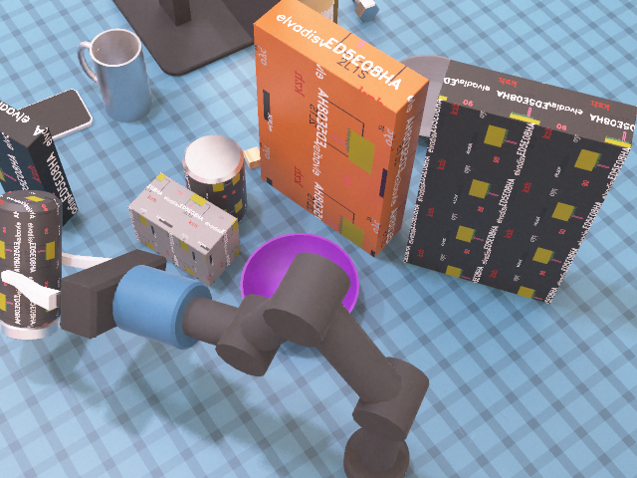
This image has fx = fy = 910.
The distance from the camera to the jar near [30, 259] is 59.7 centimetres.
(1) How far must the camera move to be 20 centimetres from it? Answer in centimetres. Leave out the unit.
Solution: 39.7
